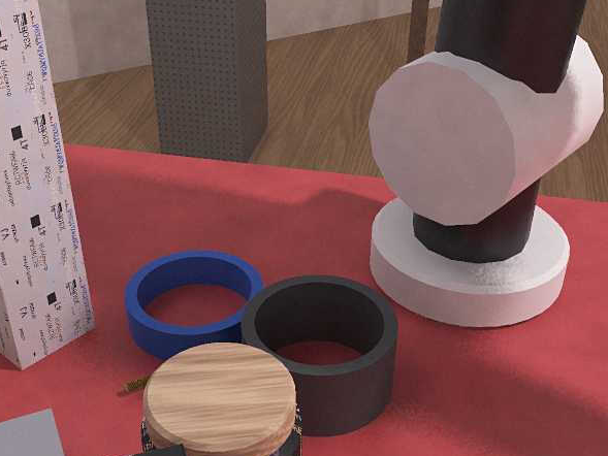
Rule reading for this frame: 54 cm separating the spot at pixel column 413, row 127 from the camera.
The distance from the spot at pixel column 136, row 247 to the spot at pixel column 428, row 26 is 350.5 cm.
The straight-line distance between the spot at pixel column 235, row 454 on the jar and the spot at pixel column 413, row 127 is 28.4 cm.
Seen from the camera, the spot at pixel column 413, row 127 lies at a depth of 54 cm.
